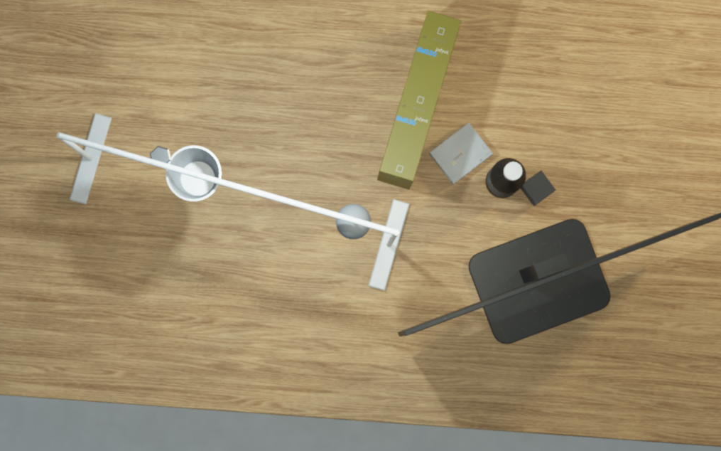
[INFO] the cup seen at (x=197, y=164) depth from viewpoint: 3.4 metres.
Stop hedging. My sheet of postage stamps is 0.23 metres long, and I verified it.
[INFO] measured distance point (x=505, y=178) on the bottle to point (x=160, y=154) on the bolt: 0.6 metres.
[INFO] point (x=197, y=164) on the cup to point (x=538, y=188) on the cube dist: 0.63 metres.
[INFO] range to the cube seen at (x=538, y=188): 3.65 metres.
